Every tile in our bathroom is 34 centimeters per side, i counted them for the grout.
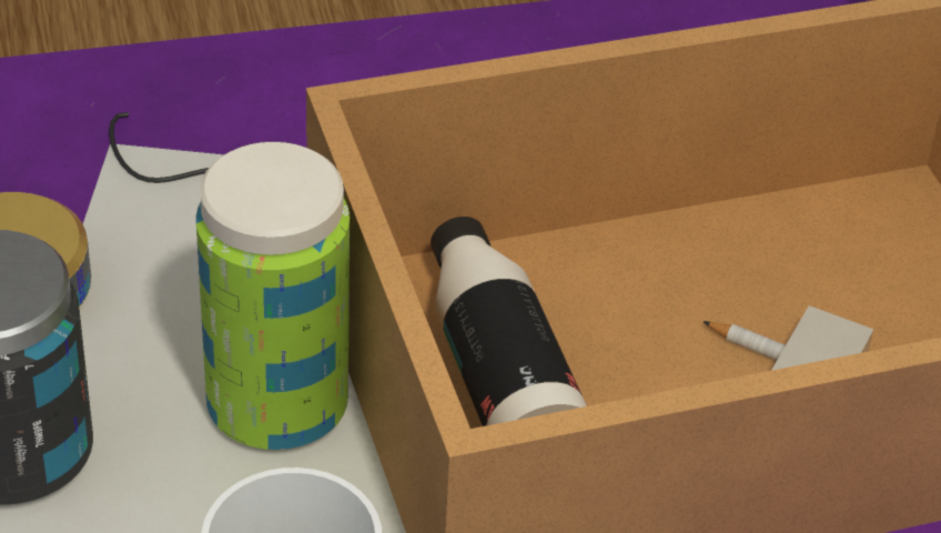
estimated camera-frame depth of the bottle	111.3 centimeters
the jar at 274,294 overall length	15.8 centimeters
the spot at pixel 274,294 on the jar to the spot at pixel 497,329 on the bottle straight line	13 centimeters
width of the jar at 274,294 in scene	7.1 centimeters
